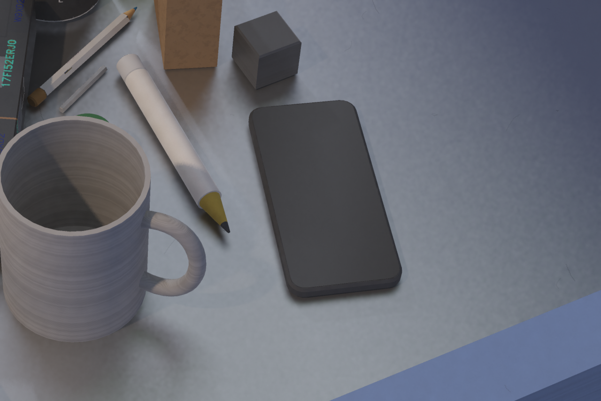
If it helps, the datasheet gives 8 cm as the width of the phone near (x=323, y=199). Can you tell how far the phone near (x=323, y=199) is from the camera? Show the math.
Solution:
Physical size = 8.0 cm (from the question)
Edge pixels: (269, 210), (377, 184)
Apparent size = √((377 - 269)² + (210 - 184)²) = 111 px
Focal length ≈ 1730 px
Distance from the camera = focal length · physical size / apparent size = 1730 · 8.0 / 111 = 124.7 cm
